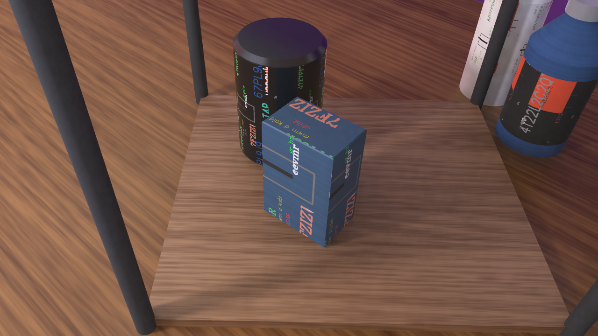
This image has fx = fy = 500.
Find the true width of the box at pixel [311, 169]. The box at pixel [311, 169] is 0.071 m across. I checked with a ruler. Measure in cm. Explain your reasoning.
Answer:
Real size ≈ 7.1 cm, as given
Answer: 7.1 cm
